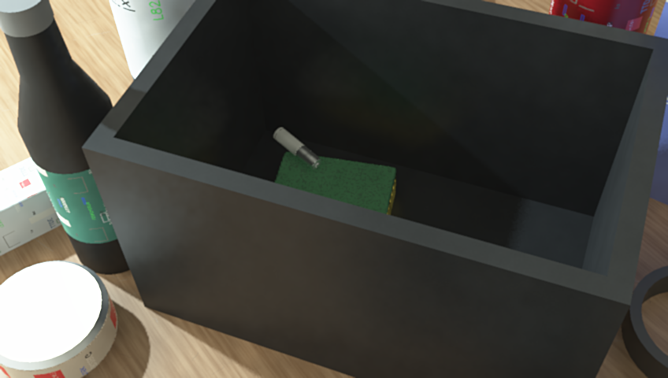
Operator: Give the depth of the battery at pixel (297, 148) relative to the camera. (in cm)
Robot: Roughly 62.3 cm.
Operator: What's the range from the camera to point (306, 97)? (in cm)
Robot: Roughly 64.3 cm.
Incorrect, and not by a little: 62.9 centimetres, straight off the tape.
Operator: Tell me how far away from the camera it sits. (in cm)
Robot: 62.9 cm.
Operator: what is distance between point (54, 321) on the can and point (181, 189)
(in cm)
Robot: Roughly 15.8 cm.
